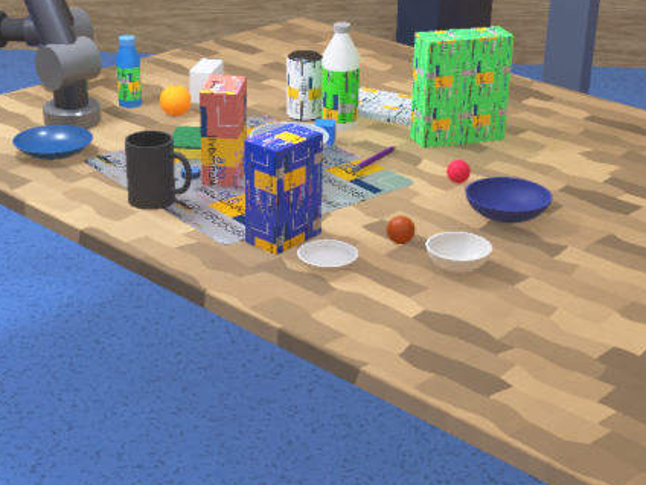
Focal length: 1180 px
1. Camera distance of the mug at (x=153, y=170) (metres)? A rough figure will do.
1.8 m
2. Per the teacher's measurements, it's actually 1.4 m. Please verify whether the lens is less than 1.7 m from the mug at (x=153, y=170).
yes
